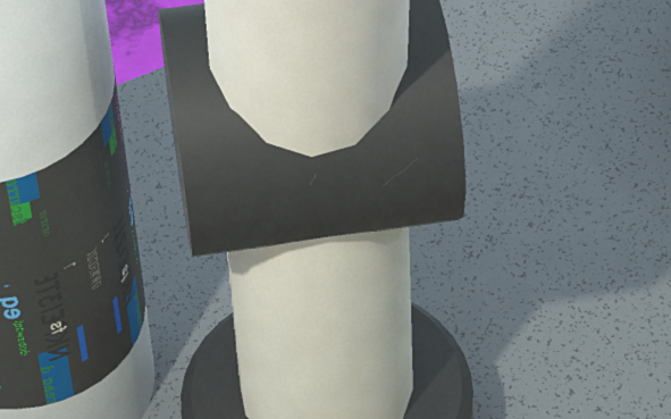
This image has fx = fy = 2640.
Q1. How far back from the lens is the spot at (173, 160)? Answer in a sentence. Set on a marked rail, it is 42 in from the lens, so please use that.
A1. The depth is 42 in.

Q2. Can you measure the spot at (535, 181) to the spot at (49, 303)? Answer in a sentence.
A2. It comes to 9 in.

